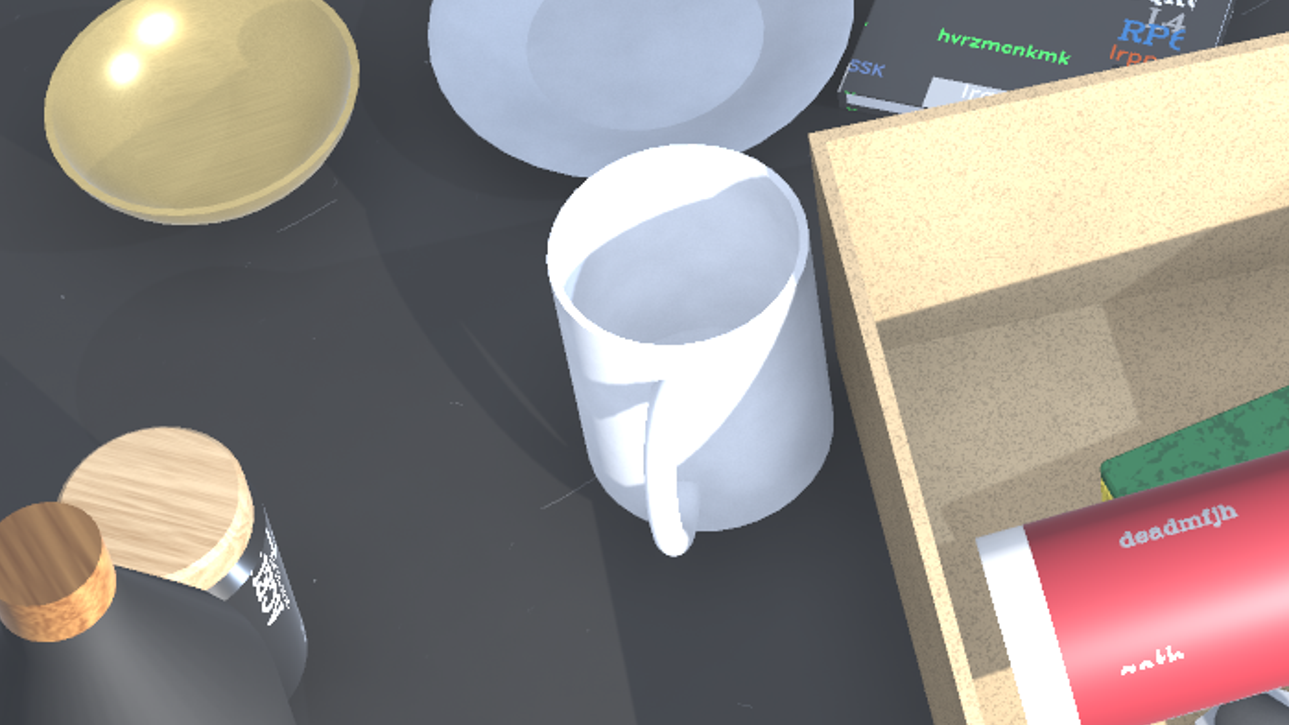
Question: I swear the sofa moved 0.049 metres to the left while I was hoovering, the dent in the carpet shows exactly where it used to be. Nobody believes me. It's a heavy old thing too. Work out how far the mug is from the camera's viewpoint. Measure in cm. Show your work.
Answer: Actual size ≈ 13.0 cm
Opposite edges: (655, 147), (738, 526)
Size in pixels = √((738 − 655)² + (526 − 147)²) = 388 px
Focal length ≈ 3860 px
Distance from the camera = focal length × actual size ÷ size in pixels = 3860 × 13.0 ÷ 388 = 129.3 cm
